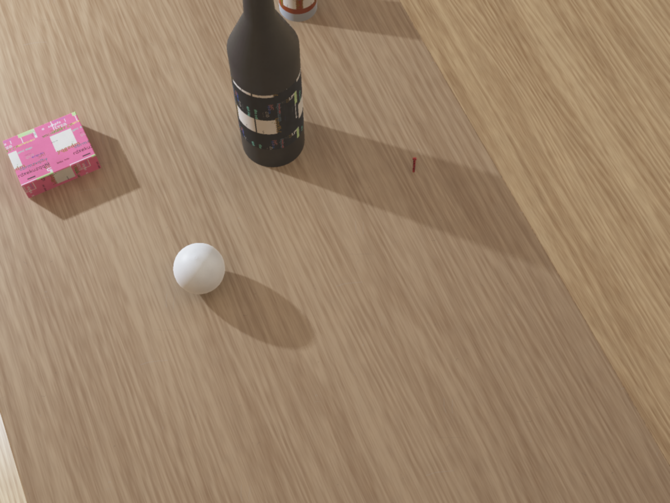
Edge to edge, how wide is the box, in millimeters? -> 90 mm
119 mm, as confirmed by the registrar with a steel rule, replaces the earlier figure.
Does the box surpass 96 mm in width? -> yes
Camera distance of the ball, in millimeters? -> 1406 mm
